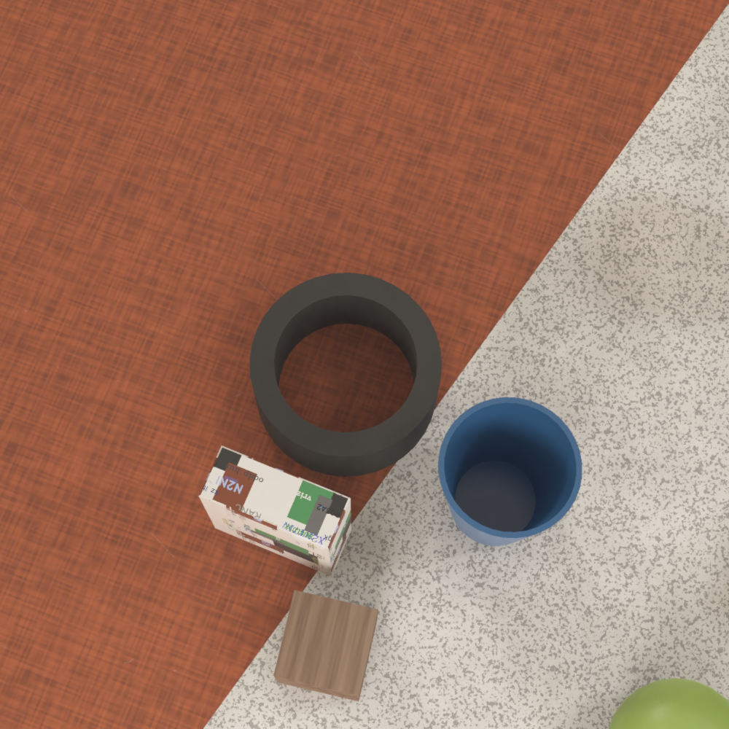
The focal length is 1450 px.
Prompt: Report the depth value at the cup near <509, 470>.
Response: Approx. 795 mm

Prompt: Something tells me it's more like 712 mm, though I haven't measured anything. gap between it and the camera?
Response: Approx. 795 mm

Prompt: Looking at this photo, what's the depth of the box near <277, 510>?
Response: Approx. 703 mm

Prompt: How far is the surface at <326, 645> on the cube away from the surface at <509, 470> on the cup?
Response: Approx. 146 mm

